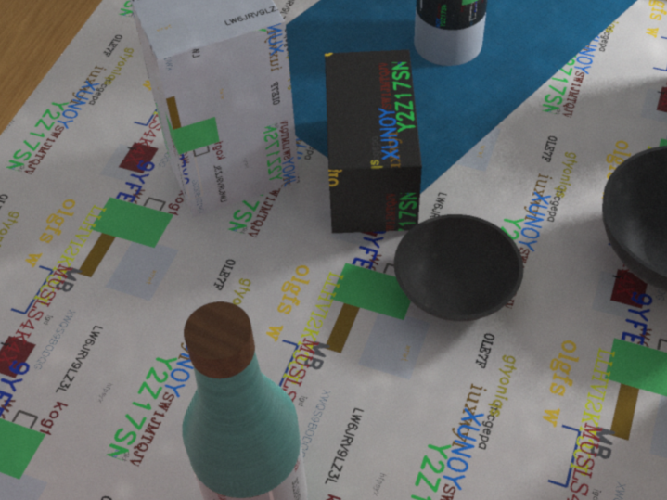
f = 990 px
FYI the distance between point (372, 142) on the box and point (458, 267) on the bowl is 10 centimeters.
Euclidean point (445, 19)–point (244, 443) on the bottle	41.4 centimeters
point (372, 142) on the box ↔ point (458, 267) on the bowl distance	10 centimeters
